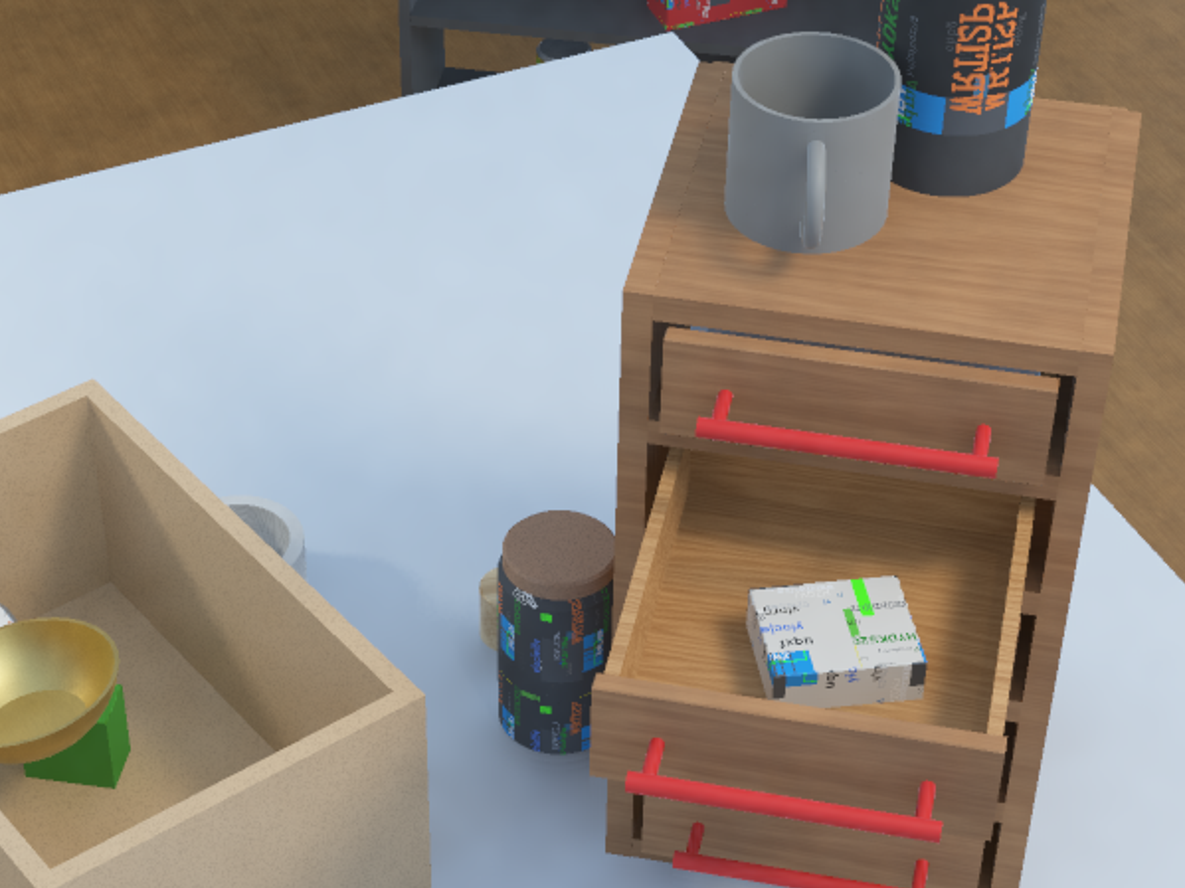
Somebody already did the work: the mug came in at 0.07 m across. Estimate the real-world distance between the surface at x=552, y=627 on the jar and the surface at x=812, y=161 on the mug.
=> 0.34 m
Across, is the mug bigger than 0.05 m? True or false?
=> true
